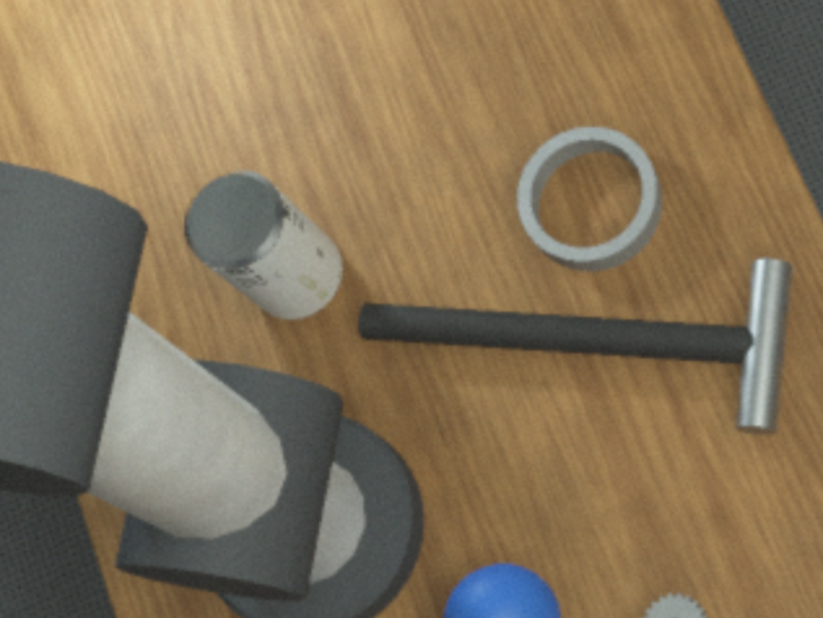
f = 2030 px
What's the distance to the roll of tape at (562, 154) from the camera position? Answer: 1.37 metres
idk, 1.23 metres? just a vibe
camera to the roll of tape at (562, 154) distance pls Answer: 1.37 metres
